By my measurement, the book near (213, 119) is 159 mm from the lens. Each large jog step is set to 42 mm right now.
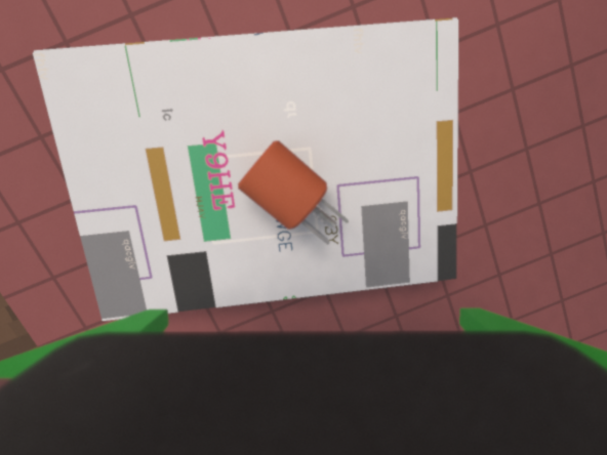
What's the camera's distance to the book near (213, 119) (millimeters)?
159 mm
